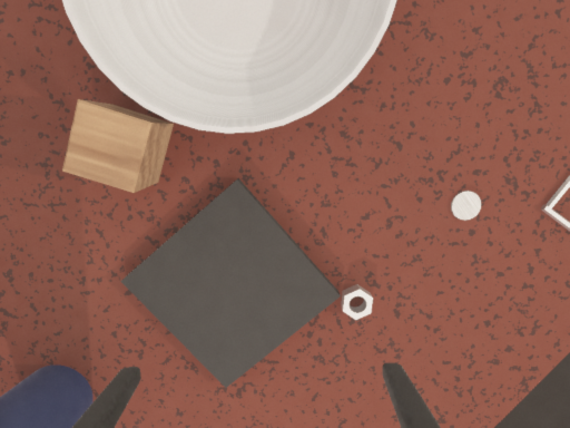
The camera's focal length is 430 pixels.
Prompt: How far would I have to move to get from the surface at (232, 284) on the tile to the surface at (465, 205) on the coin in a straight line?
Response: Around 16.6 cm, point to point.

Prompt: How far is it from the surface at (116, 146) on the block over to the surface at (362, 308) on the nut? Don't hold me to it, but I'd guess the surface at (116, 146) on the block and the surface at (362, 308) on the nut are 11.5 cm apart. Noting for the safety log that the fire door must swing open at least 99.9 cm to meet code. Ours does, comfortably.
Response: I'd say 18.9 cm.

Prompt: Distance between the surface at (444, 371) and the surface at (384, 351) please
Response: It's about 4.8 cm.

